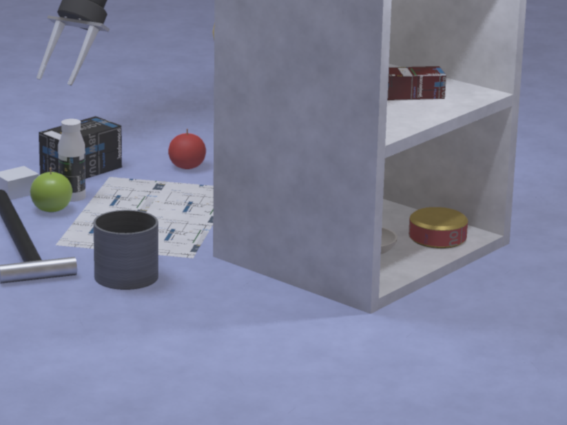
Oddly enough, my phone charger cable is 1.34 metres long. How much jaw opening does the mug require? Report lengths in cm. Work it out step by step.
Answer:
Distance from the camera: about 246.0 cm
Edges: (94, 249), (158, 249)
Size in pixels = 158 - 94 = 64 px
Focal length: about 1760 px
Actual size = distance from the camera * size in pixels / focal length = 246.0 * 64 / 1760 = 8.9 cm
